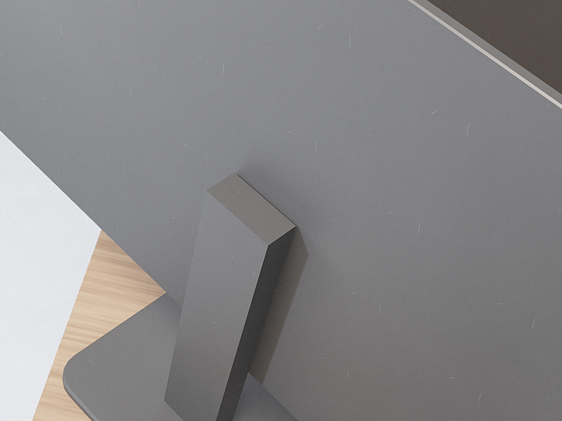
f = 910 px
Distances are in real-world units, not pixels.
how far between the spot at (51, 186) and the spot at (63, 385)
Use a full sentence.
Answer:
The distance from the spot at (51, 186) to the spot at (63, 385) is 129.7 centimetres.
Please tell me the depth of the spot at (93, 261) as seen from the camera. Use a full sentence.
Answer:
The depth of the spot at (93, 261) is 85.6 centimetres.
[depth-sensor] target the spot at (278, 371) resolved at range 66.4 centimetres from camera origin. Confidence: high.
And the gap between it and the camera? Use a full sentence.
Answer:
The spot at (278, 371) is at a depth of 66.4 centimetres.
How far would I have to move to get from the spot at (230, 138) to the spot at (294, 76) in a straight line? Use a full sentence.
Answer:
In the real scene, the spot at (230, 138) and the spot at (294, 76) are separated by 8.4 centimetres, point to point.
